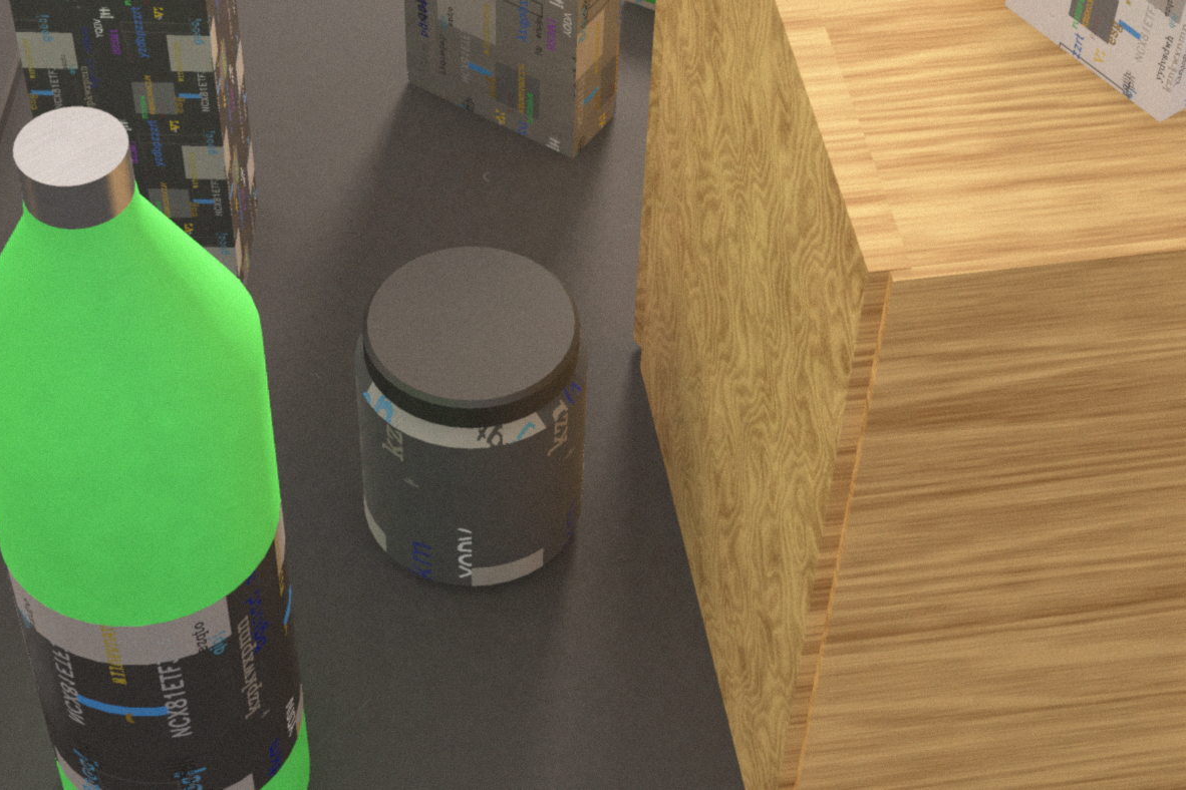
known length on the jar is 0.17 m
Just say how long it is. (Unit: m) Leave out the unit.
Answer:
0.17
